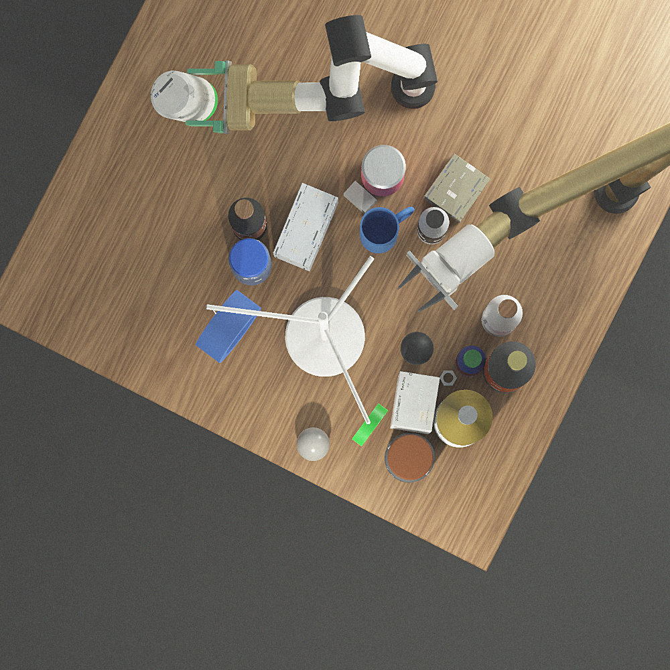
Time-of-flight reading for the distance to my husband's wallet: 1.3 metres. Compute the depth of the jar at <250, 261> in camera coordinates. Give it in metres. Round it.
4 metres
